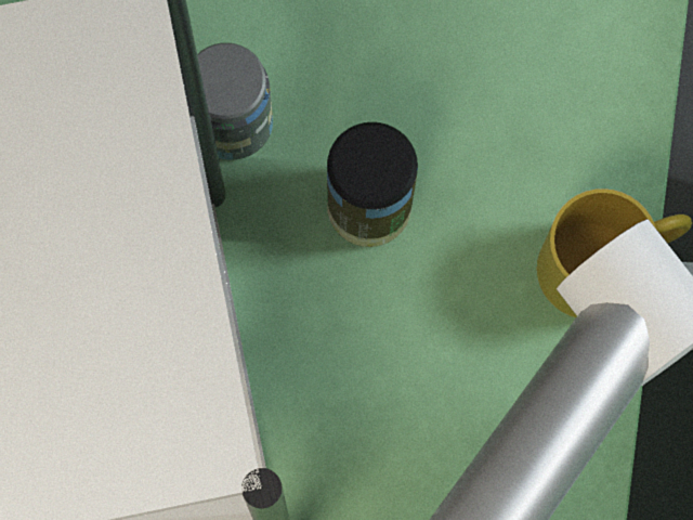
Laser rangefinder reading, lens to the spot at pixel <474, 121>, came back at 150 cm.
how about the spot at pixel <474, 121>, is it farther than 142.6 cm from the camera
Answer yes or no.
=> Yes.
